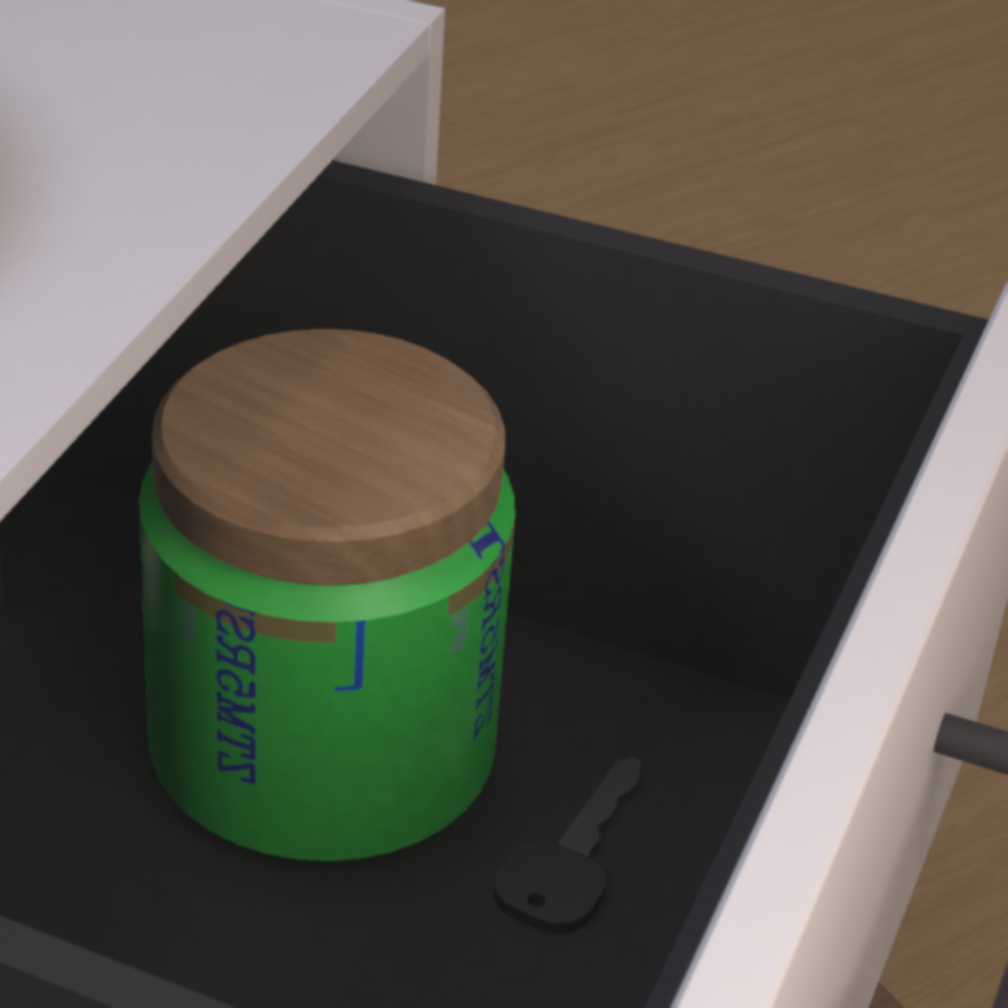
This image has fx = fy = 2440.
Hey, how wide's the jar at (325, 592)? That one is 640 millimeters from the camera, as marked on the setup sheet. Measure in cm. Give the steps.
Distance = 64.0 cm (as stated)
Opposite edges: (143, 594), (507, 594)
Apparent size = 507 - 143 = 364 px
True size = distance · apparent size / focal length = 64.0 · 364 / 2440 = 9.5 cm
